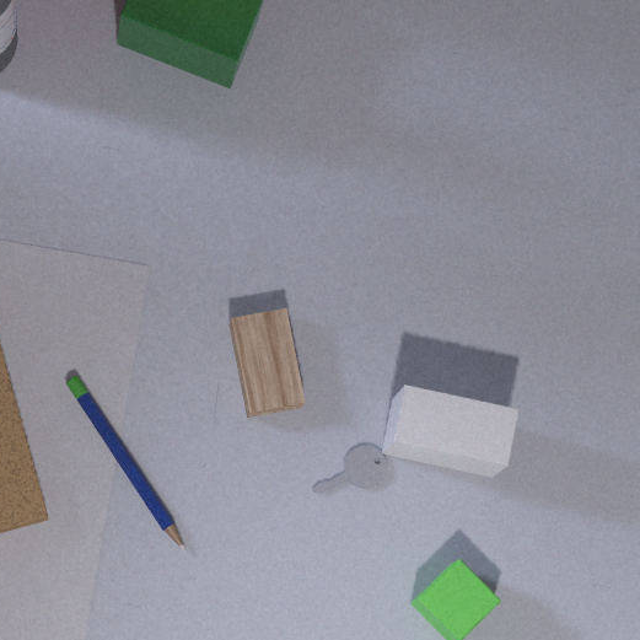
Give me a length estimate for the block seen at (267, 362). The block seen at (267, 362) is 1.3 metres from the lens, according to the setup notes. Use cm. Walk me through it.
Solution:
Distance from the camera ≈ 130.0 cm (your figure)
Endpoints: (257, 314), (276, 411)
Span in pixels = √((276 − 257)² + (411 − 314)²) = 99 px
Focal length ≈ 2470 px
Real span = distance from the camera × span in pixels ÷ focal length = 130.0 × 99 ÷ 2470 = 5.2 cm
